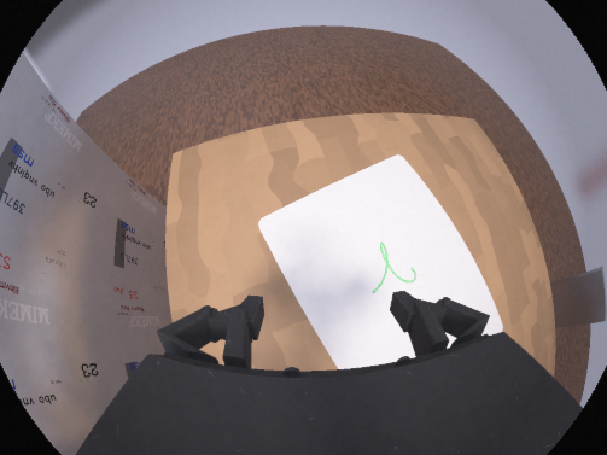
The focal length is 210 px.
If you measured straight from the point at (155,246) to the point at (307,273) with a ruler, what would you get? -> 0.444 m
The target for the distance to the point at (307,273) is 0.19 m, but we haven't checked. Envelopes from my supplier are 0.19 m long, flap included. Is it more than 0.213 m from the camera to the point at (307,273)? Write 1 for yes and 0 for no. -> 1
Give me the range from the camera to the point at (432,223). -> 0.308 m
